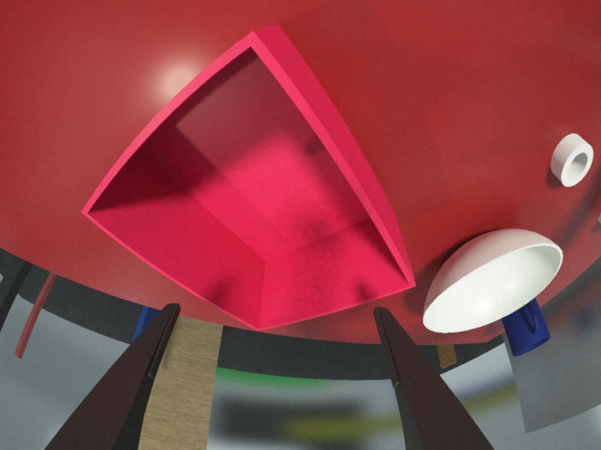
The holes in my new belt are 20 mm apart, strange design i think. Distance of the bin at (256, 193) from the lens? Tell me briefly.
214 mm, roughly.
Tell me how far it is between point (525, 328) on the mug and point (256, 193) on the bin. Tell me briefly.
It's about 496 mm.
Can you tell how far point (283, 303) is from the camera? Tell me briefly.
I'd estimate 225 mm.
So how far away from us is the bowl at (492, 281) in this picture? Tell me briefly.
I'd estimate 296 mm.
